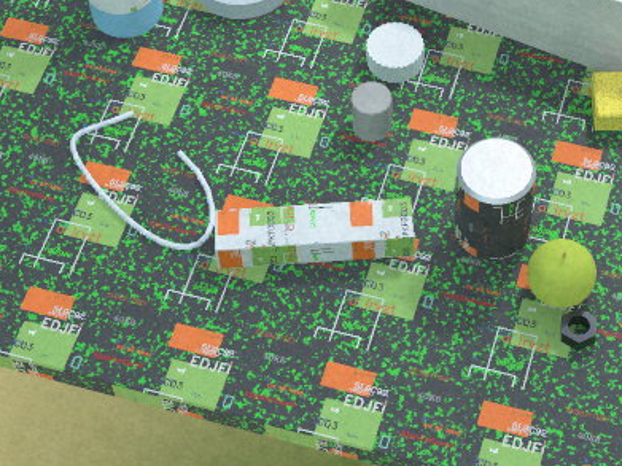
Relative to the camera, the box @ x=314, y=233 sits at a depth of 1.64 m.
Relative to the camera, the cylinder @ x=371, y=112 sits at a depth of 1.7 m.
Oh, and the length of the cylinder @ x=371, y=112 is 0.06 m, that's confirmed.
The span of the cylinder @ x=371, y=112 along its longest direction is 0.06 m.
